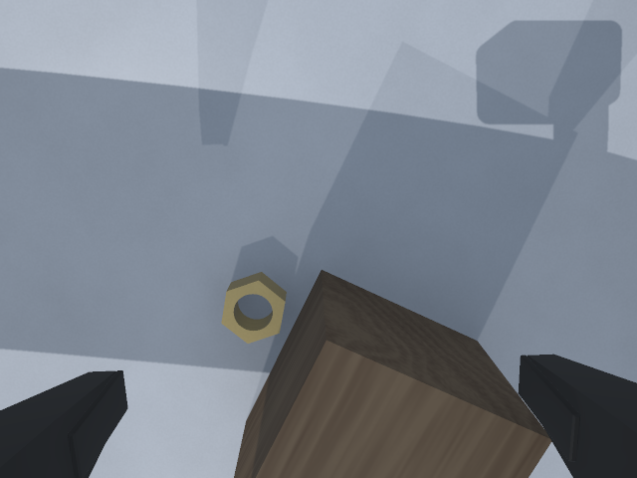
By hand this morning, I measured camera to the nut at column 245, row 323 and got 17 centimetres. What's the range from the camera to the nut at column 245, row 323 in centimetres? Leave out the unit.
17

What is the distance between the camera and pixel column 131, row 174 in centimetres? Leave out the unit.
16.4

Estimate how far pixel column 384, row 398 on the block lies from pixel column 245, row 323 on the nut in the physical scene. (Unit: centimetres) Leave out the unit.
6.5

